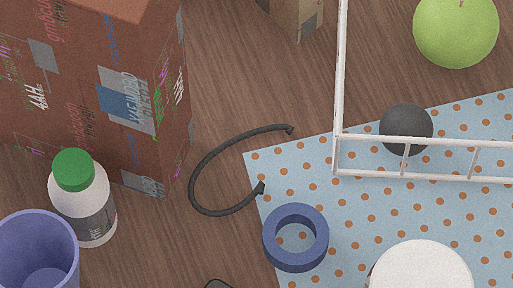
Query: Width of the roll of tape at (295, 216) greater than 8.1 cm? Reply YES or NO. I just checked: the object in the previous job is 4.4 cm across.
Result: NO
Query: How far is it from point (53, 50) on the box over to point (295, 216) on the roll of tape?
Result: about 25.9 cm
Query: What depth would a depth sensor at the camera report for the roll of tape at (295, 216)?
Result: about 116.1 cm
